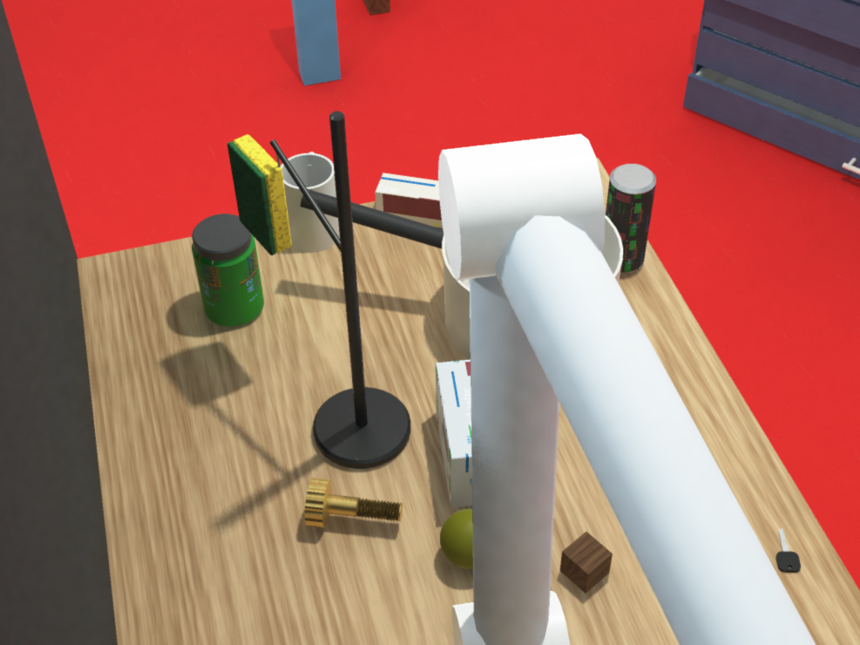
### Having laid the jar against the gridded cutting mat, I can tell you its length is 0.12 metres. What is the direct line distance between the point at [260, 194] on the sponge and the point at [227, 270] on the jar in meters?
0.17 metres.

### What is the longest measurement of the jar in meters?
0.12 metres.

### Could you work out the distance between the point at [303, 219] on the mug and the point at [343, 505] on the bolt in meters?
0.37 metres.

